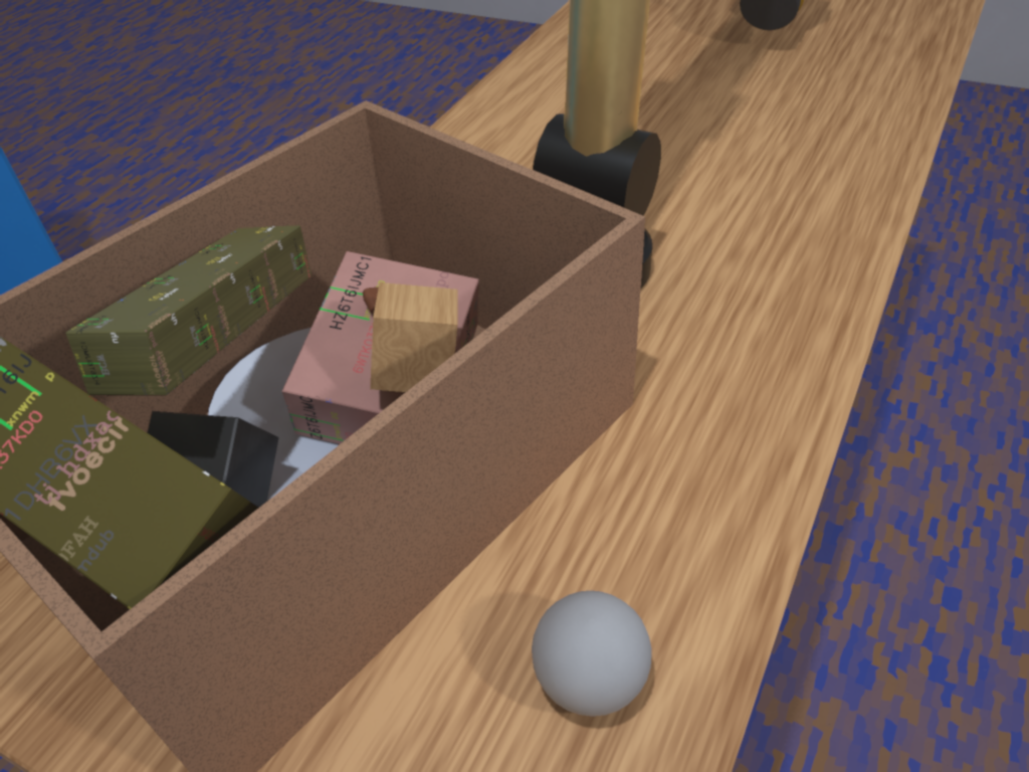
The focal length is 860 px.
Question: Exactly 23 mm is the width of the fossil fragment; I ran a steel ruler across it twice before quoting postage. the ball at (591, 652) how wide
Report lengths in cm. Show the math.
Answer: Depth: about 46.3 cm
Edges: (547, 609), (635, 696)
Apparent size = sqrt((635 - 547)^2 + (696 - 609)^2) = 124 px
Real size = depth * apparent size / focal length = 46.3 * 124 / 860 = 6.7 cm
